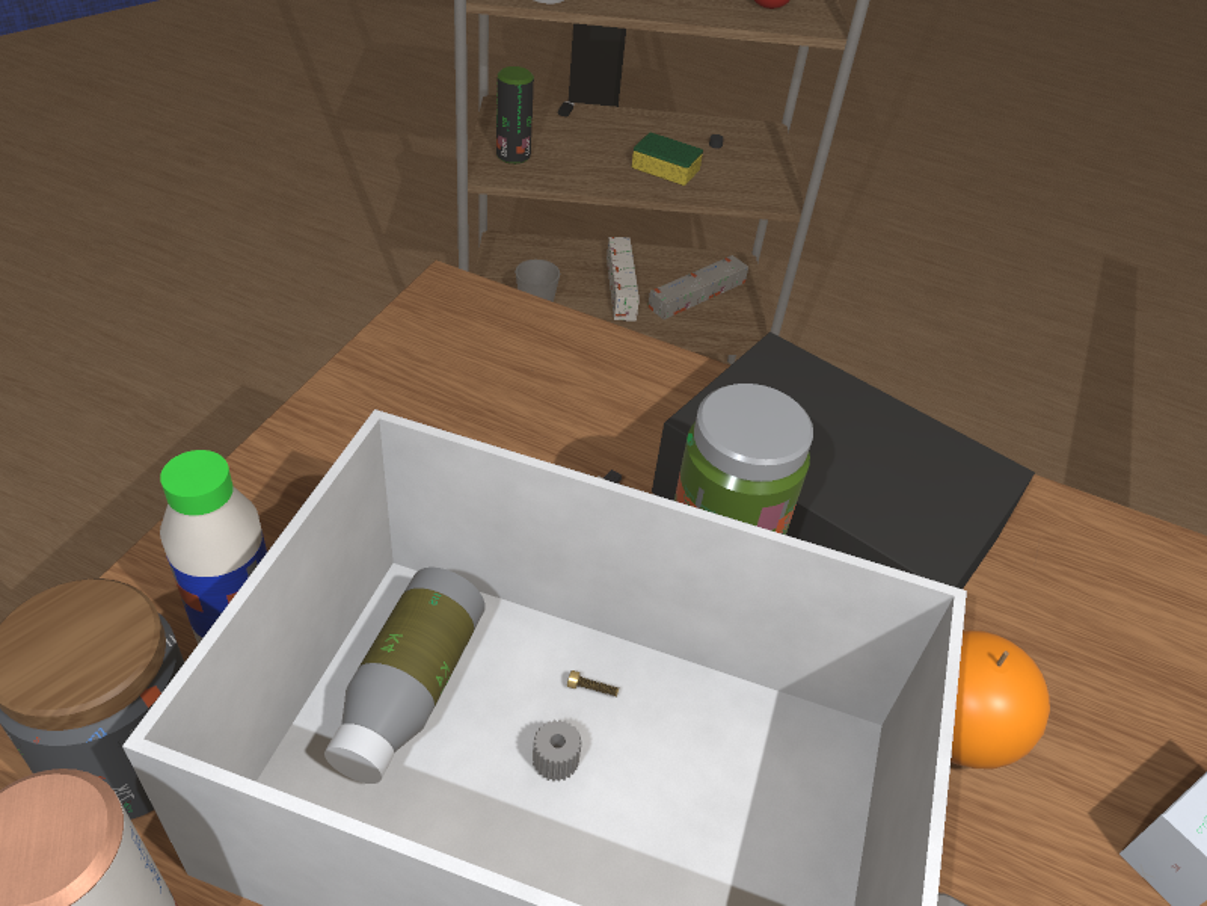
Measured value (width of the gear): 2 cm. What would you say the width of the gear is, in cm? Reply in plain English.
The width across the gear works out to 2 cm.
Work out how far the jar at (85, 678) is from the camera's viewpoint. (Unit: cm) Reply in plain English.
The depth at the jar at (85, 678) is 36 cm.
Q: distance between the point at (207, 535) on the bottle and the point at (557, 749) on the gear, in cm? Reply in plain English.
Taking depth into account, the point at (207, 535) on the bottle and the point at (557, 749) on the gear are 17 cm apart.
